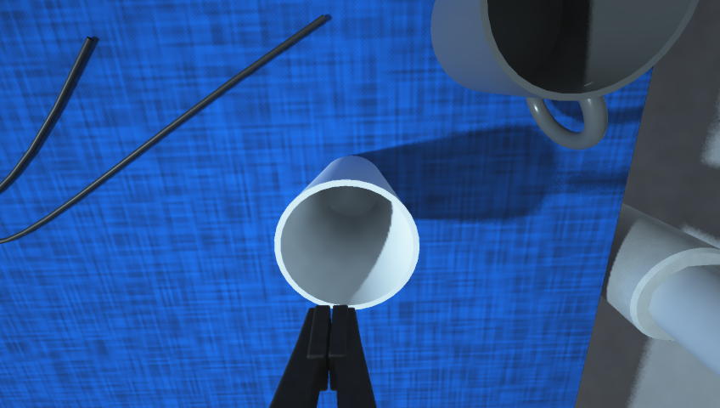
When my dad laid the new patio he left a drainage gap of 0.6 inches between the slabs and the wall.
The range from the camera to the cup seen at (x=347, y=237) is 9.6 inches.
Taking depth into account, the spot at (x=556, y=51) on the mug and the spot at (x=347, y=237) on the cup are 7.3 inches apart.
